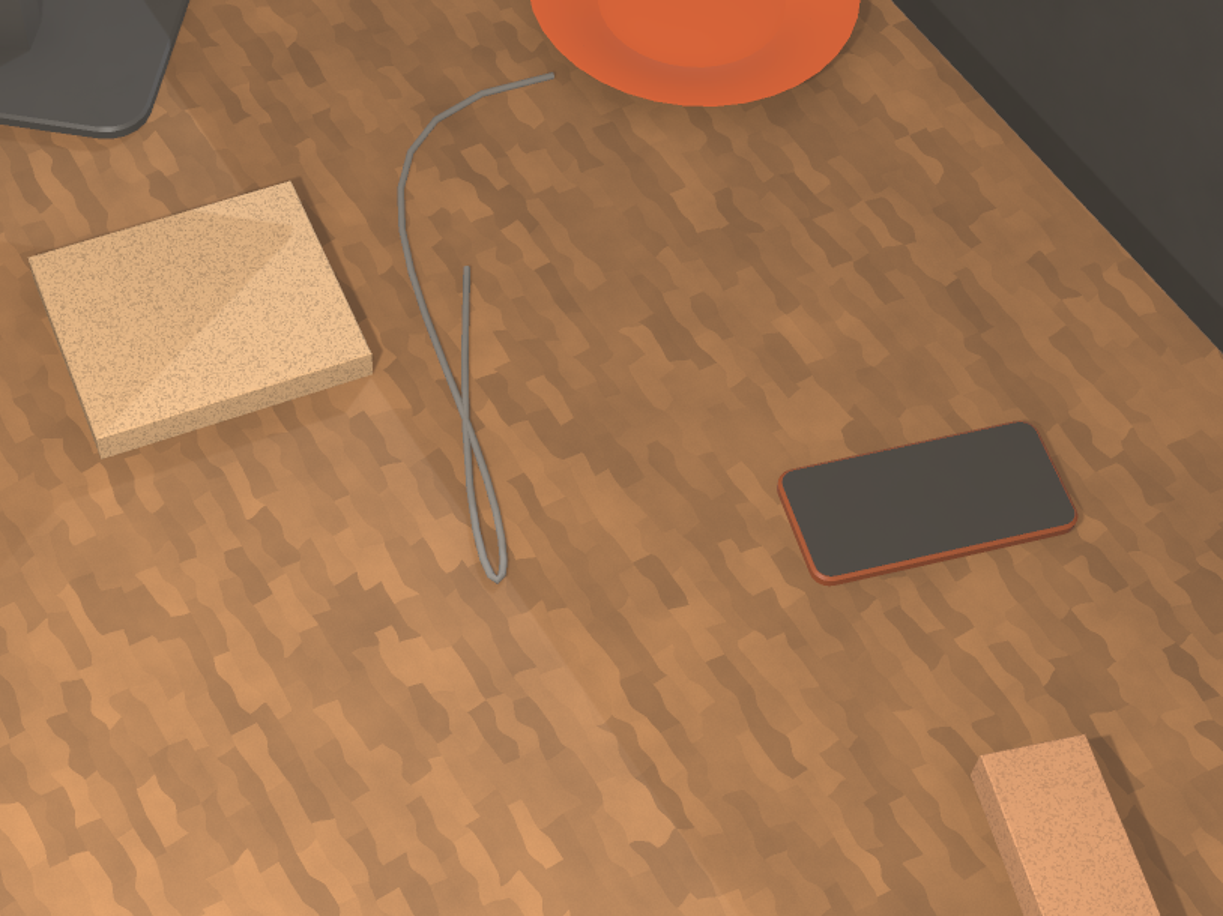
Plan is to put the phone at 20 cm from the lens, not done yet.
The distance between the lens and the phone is 115 cm.
